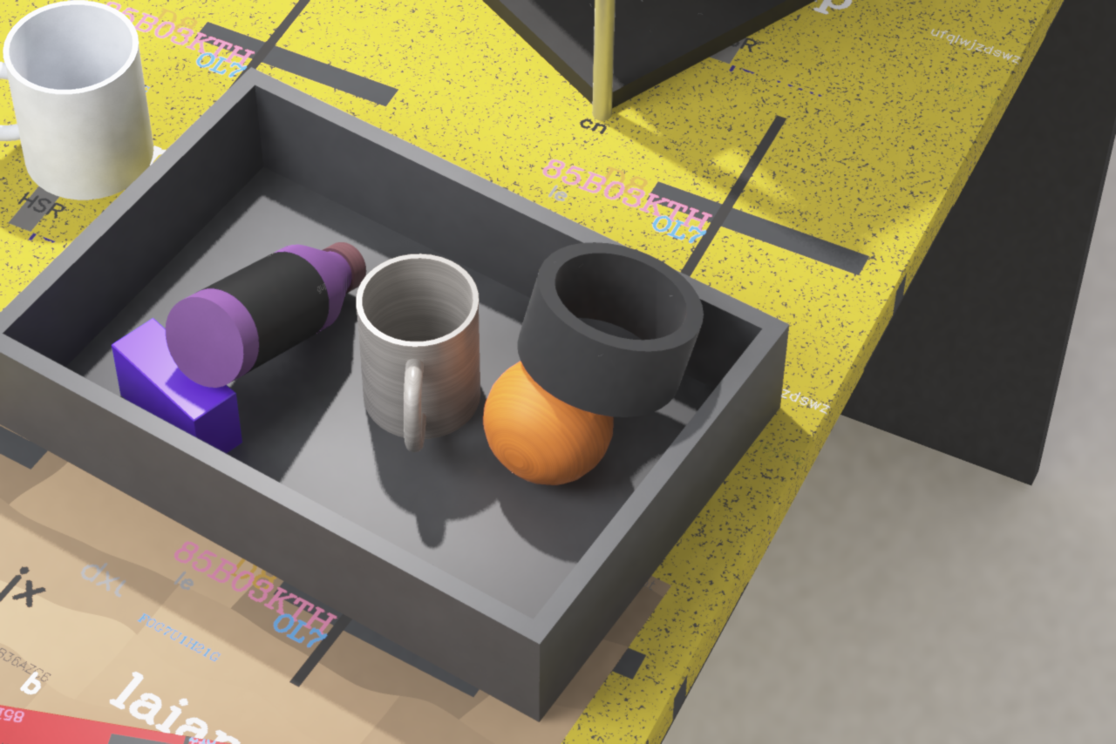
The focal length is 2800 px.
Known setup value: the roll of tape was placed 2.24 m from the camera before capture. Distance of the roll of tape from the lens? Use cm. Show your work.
Distance from the camera ≈ 224.0 cm (your figure)
No estimate is needed, so the answer is 224.0 cm.
